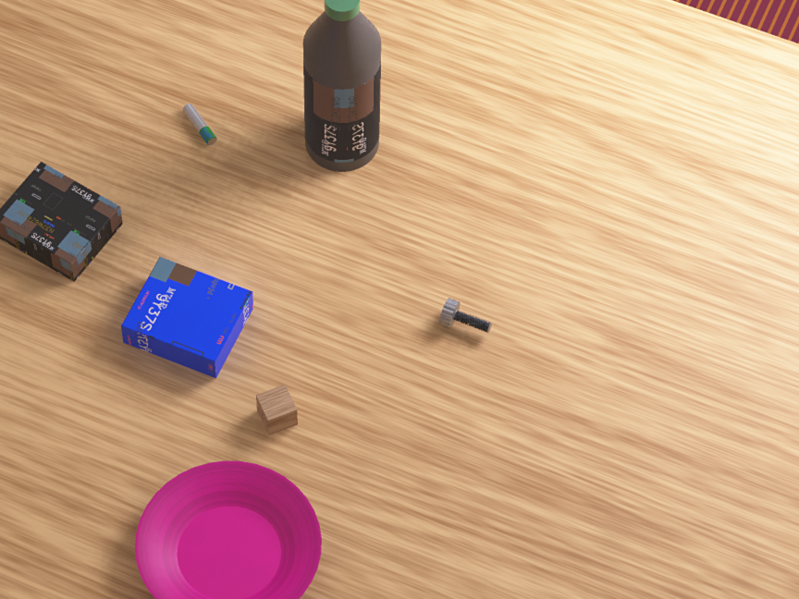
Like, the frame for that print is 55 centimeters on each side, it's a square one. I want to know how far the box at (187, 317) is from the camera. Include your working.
Physical size ≈ 9.3 cm
Edges: (137, 297), (238, 336)
Size in pixels = √((238 − 137)² + (336 − 297)²) = 108 px
Focal length ≈ 2660 px
Depth = focal length × physical size / size in pixels = 2660 × 9.3 / 108 = 229.1 cm
